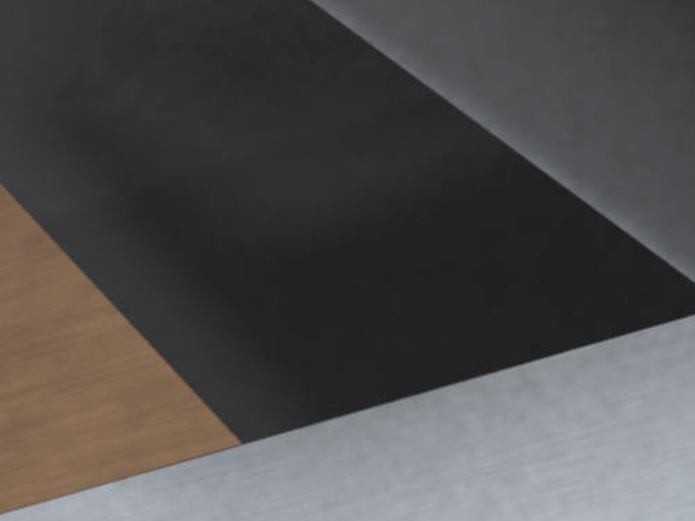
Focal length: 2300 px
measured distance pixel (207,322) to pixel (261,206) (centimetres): 10
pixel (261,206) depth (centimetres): 115
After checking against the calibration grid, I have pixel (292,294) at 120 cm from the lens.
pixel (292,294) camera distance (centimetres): 120
